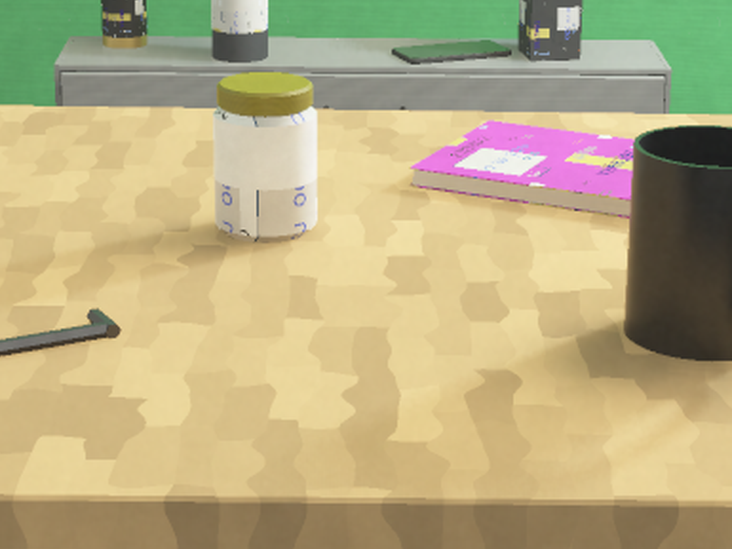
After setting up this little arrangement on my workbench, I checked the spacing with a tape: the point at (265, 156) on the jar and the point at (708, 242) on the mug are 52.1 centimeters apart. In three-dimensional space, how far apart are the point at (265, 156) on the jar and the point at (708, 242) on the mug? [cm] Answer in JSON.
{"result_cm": 52.1}
